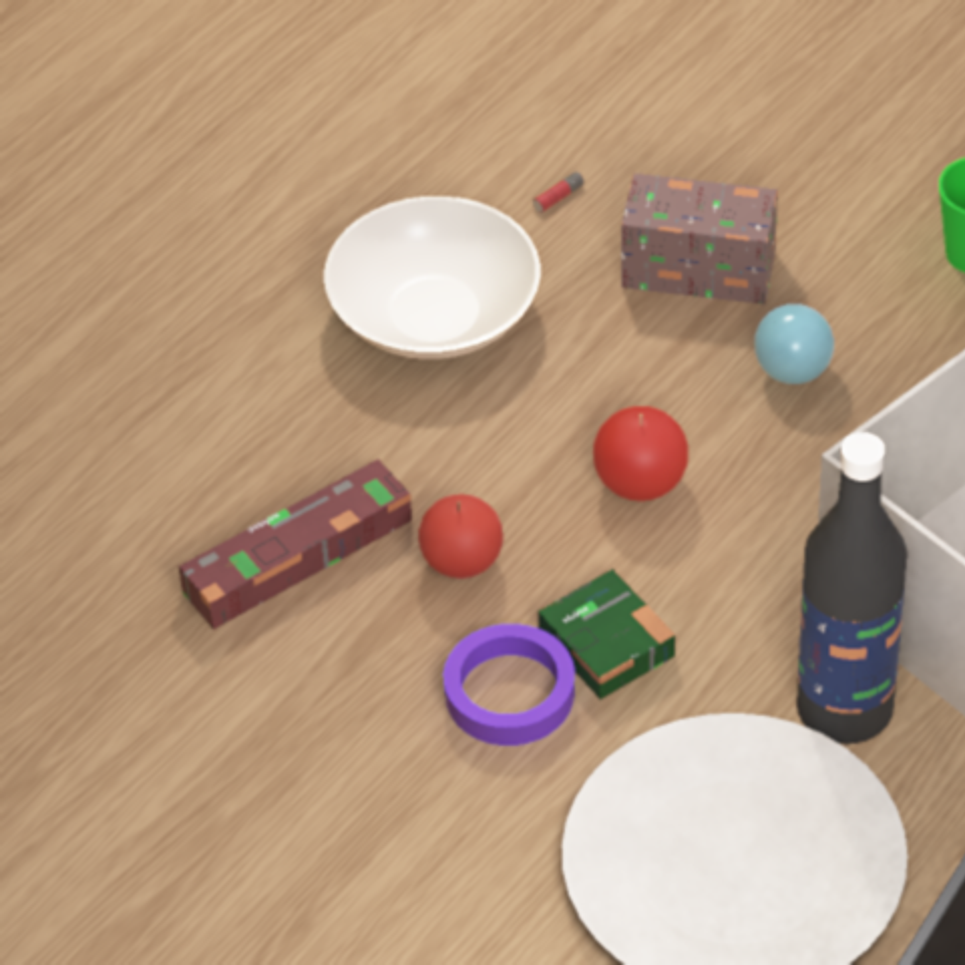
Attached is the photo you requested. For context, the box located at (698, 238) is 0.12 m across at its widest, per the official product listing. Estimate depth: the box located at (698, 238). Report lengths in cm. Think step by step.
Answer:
Actual span = 12.0 cm (from the question)
Edges: (621, 229), (775, 247)
Span in the image = √((775 - 621)² + (247 - 229)²) = 155 px
Focal length ≈ 3570 px
Distance from the camera = focal length · actual span / span in the image = 3570 · 12.0 / 155 = 276.4 cm
